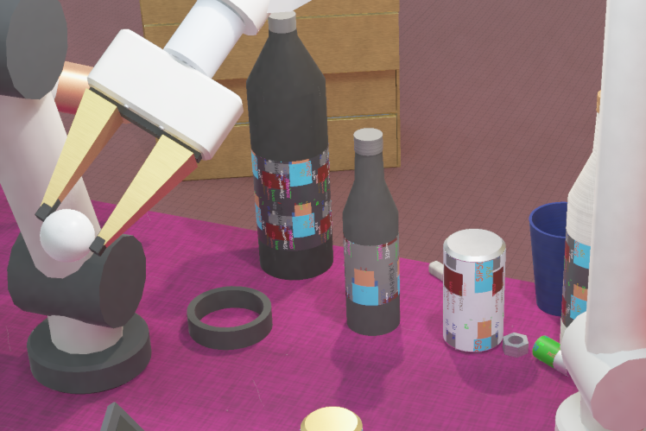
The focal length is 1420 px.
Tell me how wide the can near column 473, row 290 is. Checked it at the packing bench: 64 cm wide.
That 64 cm doesn't fit this picture. I'd estimate 64 millimeters.

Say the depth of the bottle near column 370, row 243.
about 1503 millimeters

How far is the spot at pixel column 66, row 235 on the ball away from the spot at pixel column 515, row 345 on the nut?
about 561 millimeters

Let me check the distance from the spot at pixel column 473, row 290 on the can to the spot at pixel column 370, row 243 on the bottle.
about 120 millimeters

